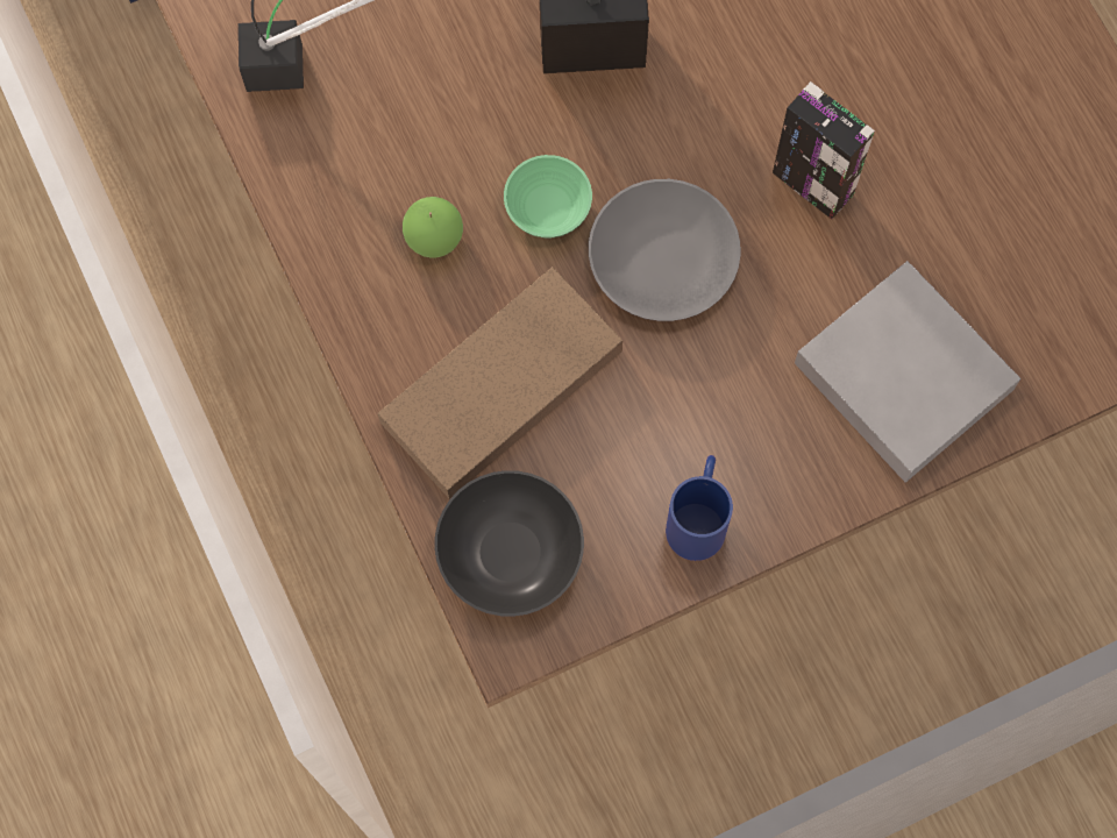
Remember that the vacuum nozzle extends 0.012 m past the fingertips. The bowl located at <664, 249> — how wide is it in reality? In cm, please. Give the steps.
Distance ≈ 240.0 cm
Endpoints: (589, 250), (739, 250)
Apparent span = 739 - 589 = 150 px
Focal length ≈ 2130 px
Physical span = distance × apparent span / focal length = 240.0 × 150 / 2130 = 16.9 cm
